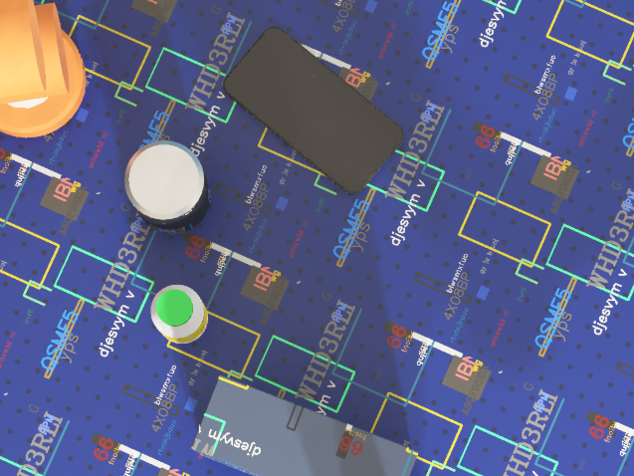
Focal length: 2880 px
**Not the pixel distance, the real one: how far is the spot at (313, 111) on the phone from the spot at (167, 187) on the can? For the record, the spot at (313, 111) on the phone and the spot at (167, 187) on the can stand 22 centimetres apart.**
22 centimetres

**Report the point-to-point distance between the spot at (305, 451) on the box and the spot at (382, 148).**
41 centimetres

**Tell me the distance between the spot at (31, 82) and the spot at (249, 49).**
49 centimetres

